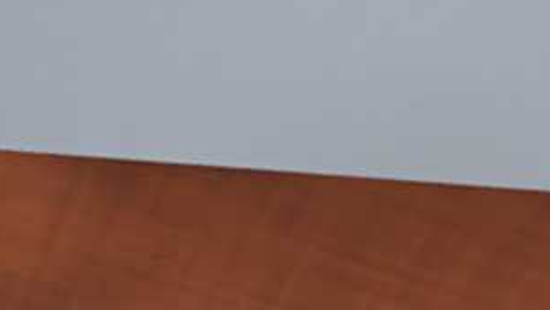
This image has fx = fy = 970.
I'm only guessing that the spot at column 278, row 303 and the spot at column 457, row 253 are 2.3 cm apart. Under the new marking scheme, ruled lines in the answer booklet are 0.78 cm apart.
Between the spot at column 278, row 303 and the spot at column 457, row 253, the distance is 3.8 cm.
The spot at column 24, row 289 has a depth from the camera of 19.9 cm.
